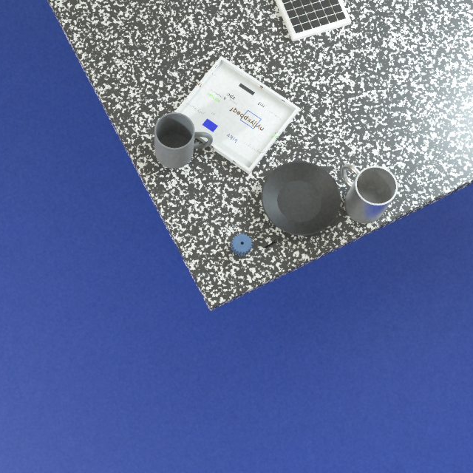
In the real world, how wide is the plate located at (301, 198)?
roughly 15 cm
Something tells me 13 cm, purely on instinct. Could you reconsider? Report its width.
roughly 15 cm
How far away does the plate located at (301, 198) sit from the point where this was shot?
roughly 174 cm
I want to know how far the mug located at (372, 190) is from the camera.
roughly 174 cm
